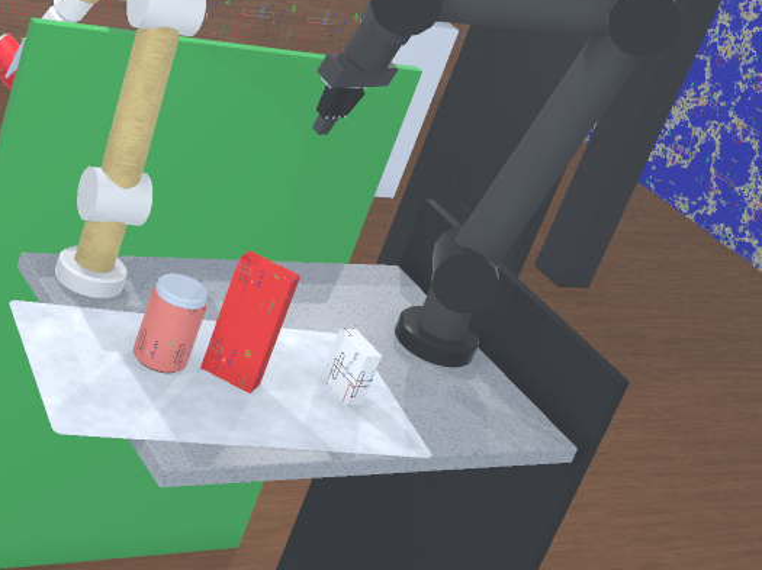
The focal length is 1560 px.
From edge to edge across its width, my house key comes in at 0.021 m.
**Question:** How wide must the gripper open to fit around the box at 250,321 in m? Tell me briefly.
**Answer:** The box at 250,321 measures 0.09 m across.

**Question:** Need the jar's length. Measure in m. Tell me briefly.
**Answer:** The overall length of the jar works out to 0.14 m.

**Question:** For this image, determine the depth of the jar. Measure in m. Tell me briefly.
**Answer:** Seen from the camera, the jar lies at a depth of 2.16 m.

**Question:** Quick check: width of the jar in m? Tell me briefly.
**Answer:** The jar has a width of 0.08 m.

